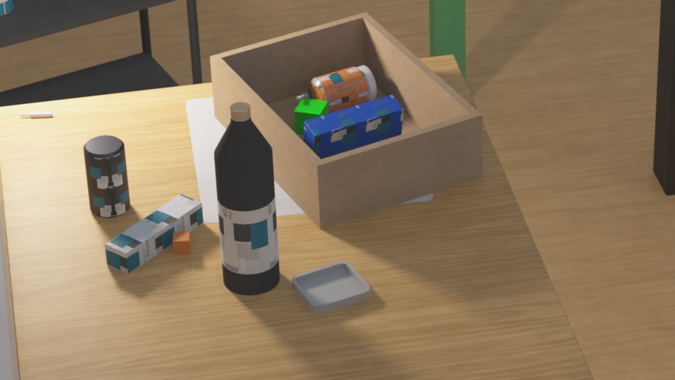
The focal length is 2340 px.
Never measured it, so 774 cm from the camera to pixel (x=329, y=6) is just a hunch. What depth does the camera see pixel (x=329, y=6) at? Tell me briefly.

In camera coordinates, pixel (x=329, y=6) has a depth of 632 cm.

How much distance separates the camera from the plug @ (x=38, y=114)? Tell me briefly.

In camera coordinates, the plug @ (x=38, y=114) has a depth of 405 cm.

